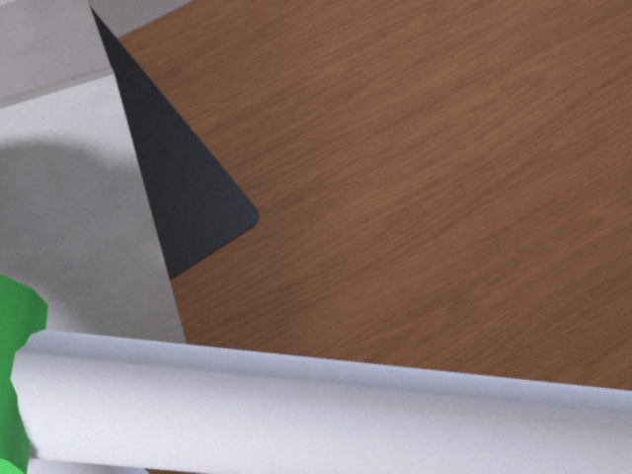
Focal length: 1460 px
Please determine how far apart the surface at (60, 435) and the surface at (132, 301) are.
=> 35.6 cm.
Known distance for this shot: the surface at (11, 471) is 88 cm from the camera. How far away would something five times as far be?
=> 440 cm.
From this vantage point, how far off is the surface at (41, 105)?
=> 97 cm.
